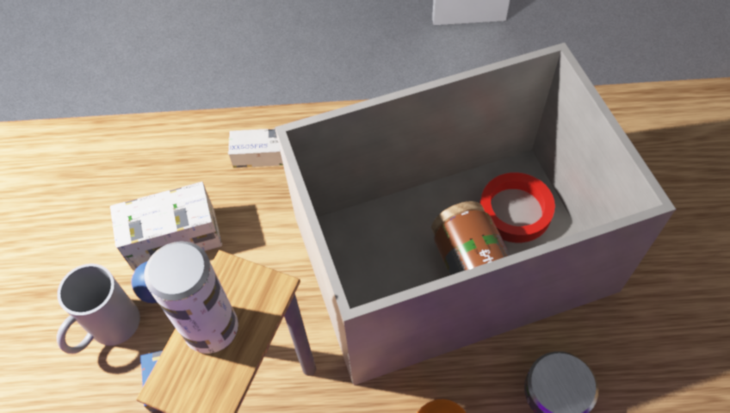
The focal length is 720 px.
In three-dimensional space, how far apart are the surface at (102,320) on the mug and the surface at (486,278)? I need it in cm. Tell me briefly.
Around 47.4 centimeters, point to point.

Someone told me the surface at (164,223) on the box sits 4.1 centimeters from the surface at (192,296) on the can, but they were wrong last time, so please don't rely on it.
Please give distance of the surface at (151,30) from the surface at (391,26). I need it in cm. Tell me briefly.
About 79.6 centimeters, straight-line.

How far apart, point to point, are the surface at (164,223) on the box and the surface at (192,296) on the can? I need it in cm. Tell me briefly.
My estimate is 41.3 centimeters.

